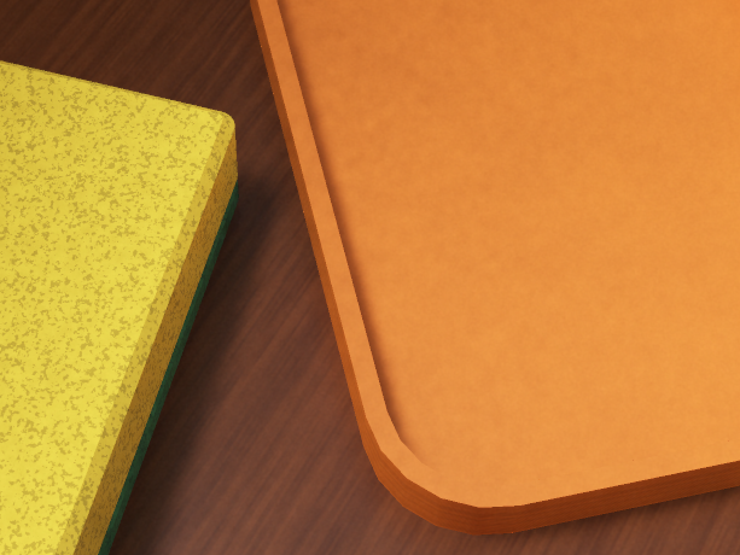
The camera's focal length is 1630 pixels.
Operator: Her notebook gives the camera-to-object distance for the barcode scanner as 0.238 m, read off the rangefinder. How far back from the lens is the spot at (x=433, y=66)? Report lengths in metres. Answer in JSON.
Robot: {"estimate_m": 0.317}
